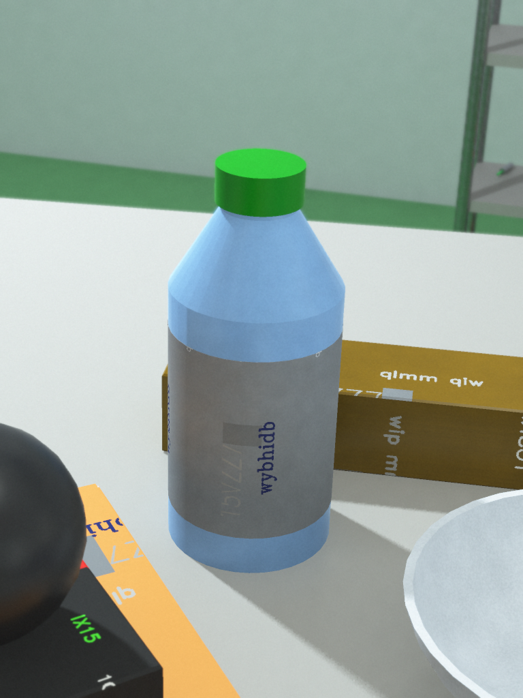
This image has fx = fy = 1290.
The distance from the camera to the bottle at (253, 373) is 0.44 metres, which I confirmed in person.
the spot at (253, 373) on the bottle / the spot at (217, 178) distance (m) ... 0.07
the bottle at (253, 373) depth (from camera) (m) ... 0.44
